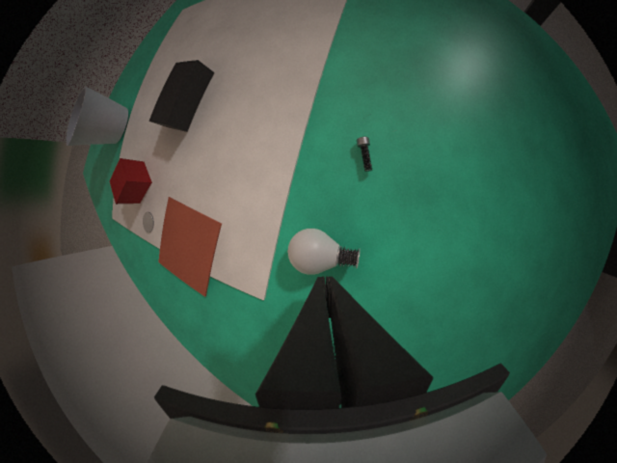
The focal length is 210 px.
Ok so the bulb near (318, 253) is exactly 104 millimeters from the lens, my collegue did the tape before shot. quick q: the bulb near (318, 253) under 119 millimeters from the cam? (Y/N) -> Y.
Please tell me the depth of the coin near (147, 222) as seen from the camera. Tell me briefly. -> The depth of the coin near (147, 222) is 161 millimeters.
